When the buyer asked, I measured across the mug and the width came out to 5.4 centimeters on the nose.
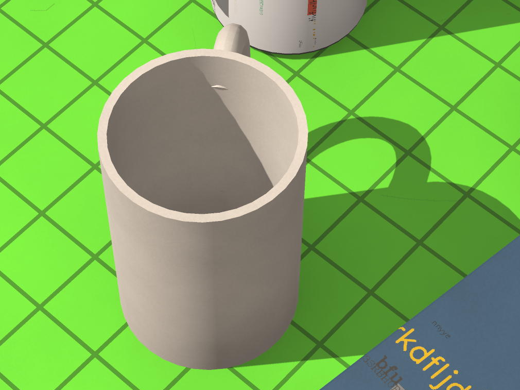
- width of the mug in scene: 5.4 centimeters
